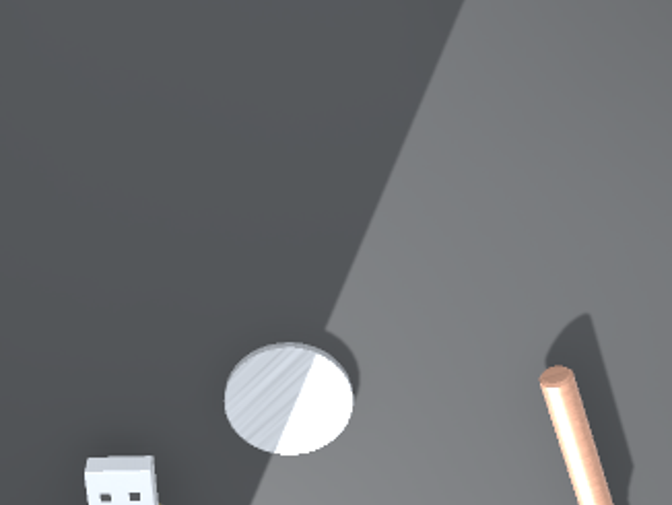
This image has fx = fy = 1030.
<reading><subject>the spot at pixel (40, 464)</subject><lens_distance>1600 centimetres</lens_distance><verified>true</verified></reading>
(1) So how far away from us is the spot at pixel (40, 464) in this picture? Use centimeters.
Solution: I think there's been a mix-up: it looks like 18.9 centimetres, not 1600 centimetres.
